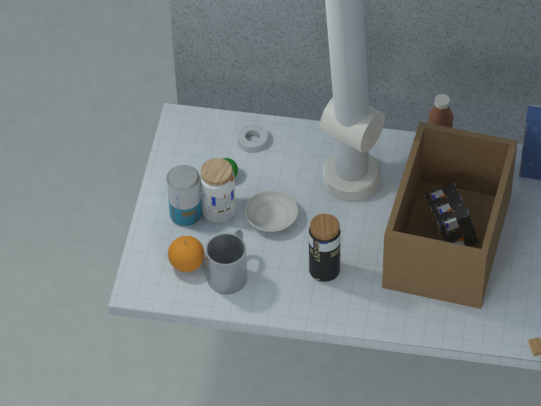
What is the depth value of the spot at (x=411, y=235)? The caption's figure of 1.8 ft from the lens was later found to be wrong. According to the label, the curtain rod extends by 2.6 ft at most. About 12.5 ft.
